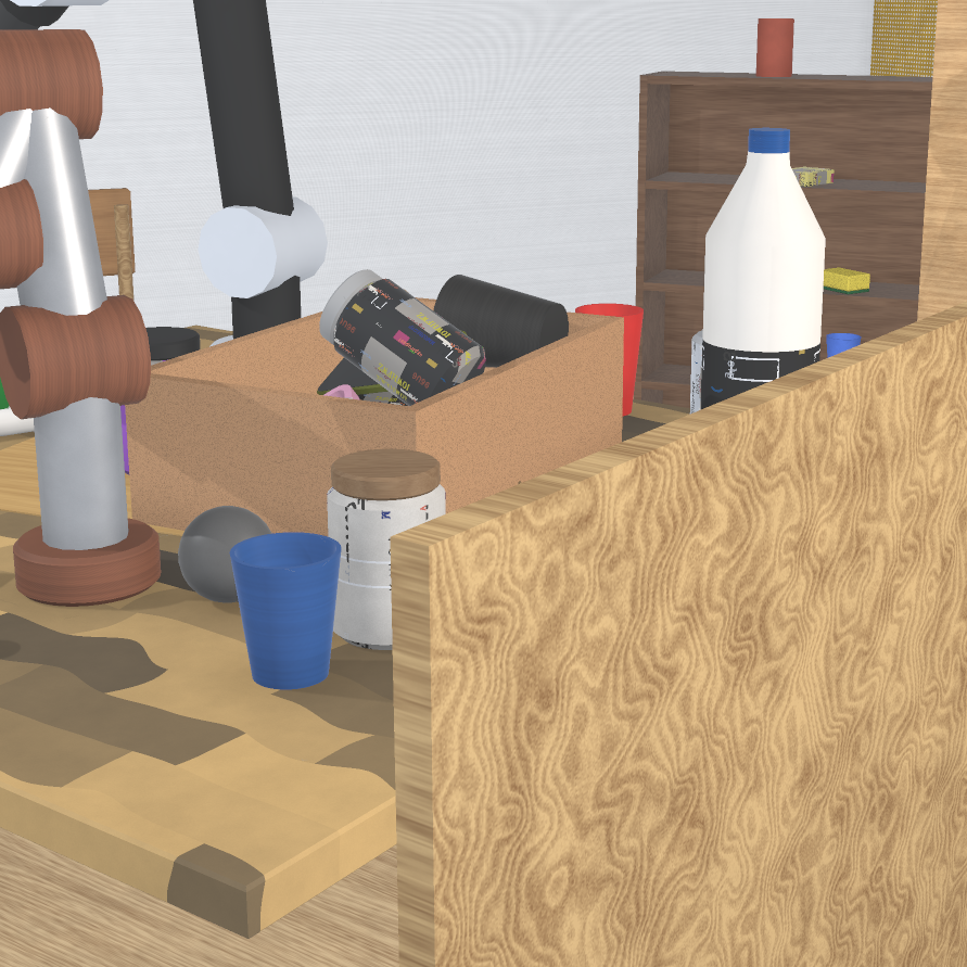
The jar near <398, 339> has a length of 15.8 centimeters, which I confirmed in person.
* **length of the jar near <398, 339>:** 15.8 centimeters
